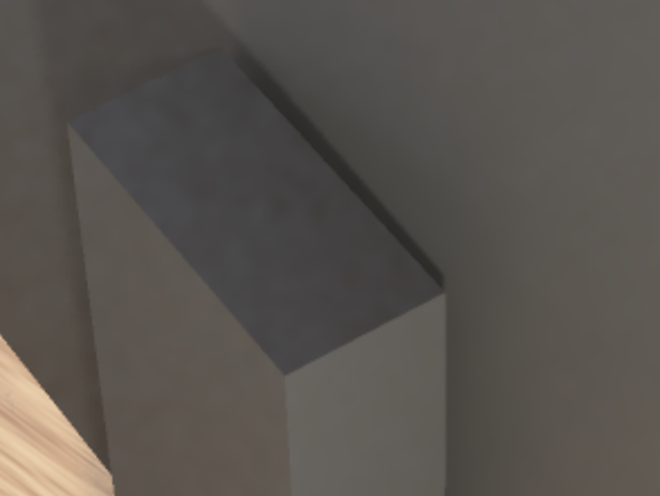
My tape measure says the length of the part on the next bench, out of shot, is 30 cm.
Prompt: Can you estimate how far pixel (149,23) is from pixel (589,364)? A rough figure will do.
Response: 11 cm

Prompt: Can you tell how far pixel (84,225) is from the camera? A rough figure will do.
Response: 46 cm

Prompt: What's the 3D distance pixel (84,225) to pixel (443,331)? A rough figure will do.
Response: 6 cm

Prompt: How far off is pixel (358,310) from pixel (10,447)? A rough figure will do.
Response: 35 cm

